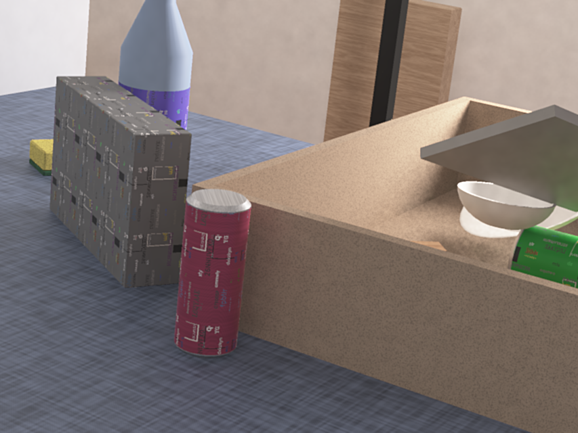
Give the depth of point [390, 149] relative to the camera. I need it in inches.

I'd estimate 54.9 inches.

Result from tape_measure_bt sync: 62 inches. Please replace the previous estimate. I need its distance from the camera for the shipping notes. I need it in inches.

The camera is 62 inches from point [390, 149].

